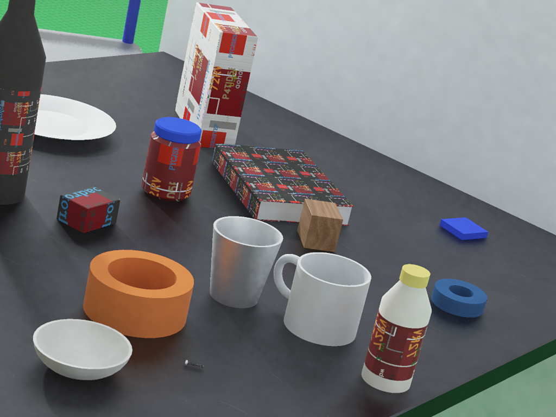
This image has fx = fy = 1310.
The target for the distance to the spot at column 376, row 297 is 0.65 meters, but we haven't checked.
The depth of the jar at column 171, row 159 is 1.72 meters.
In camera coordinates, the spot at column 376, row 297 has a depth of 1.61 meters.
